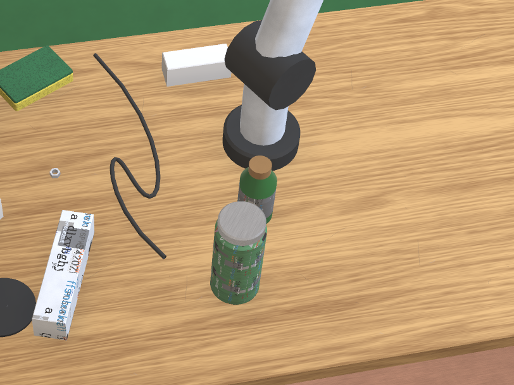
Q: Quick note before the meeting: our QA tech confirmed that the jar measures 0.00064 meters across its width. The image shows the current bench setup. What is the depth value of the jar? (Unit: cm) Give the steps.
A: 0.00064 meters can't be right, so I'll go by the picture.
Real span: about 6.3 cm
Endpoints: (212, 250), (263, 255)
Span in pixels = sqrt((263 - 212)^2 + (255 - 250)^2) = 51 px
Focal length: about 1210 px
Depth = focal length * real span / span in pixels = 1210 * 6.3 / 51 = 149.5 cm
